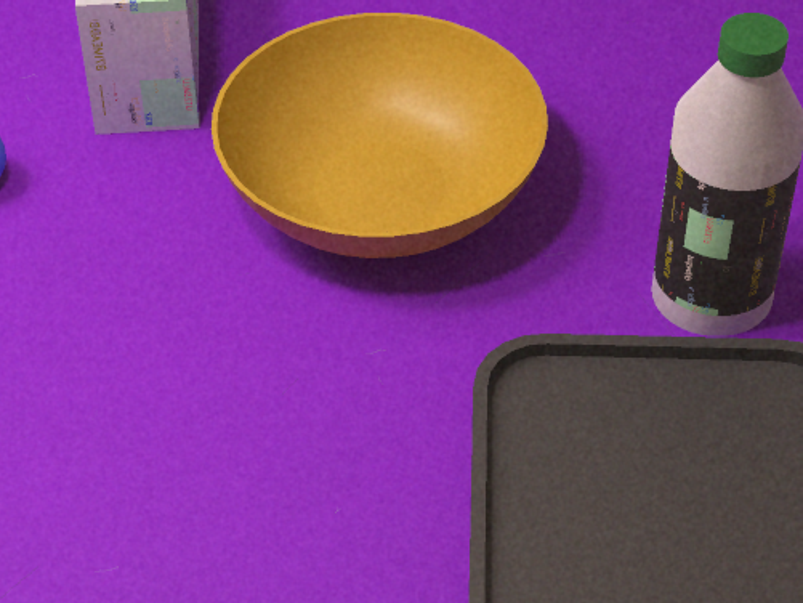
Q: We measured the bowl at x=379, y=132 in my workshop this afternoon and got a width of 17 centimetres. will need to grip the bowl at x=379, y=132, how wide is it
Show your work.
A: Physical size ≈ 17.0 cm (as stated)
There's nothing to calculate: the width is 17.0 cm.
